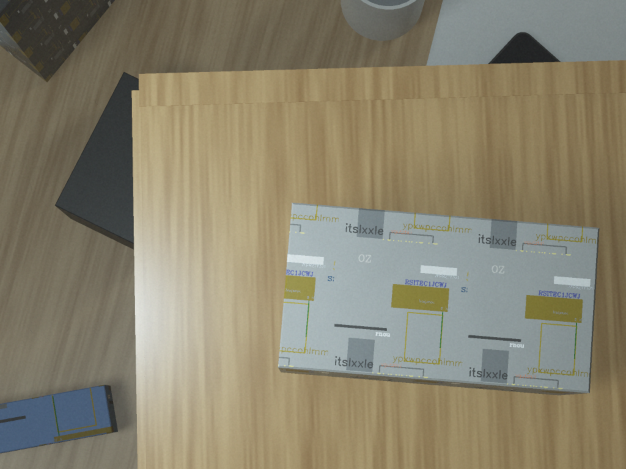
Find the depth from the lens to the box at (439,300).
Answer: 60.9 cm
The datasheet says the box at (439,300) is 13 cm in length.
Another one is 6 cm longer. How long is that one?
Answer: 19 cm
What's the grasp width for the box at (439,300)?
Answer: 7.3 cm
